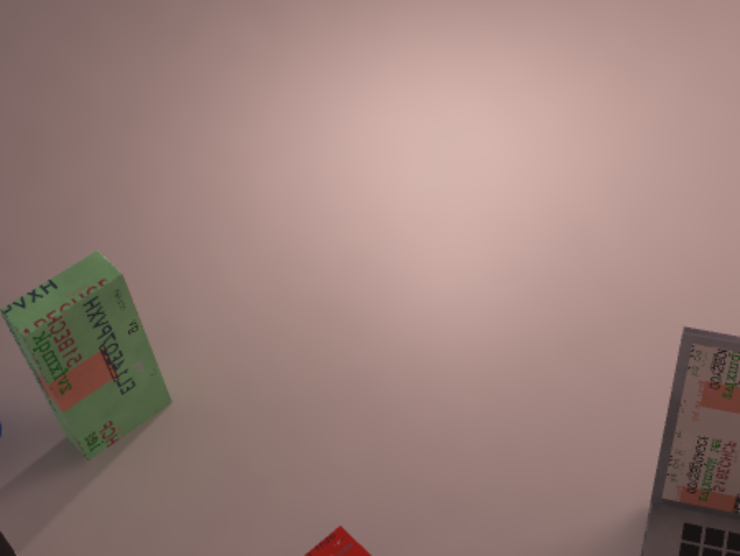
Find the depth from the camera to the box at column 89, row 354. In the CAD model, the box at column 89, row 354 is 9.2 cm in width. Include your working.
True size = 9.2 cm (given)
Opposite edges: (38, 384), (141, 329)
Apparent size = √((141 - 38)² + (384 - 329)²) = 117 px
Focal length ≈ 1220 px
Distance = focal length · true size / apparent size = 1220 · 9.2 / 117 = 95.9 cm
